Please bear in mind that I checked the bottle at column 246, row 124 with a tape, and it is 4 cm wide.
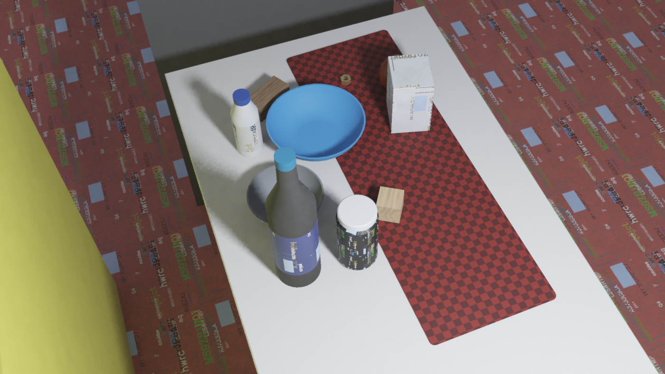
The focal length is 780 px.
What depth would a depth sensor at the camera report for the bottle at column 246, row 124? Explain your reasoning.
True span ≈ 4.0 cm (as stated)
Edge pixels: (233, 125), (259, 120)
Span in the image = √((259 − 233)² + (125 − 120)²) = 26 px
Depth = focal length × true span / span in the image = 780 × 4.0 / 26 = 120.0 cm
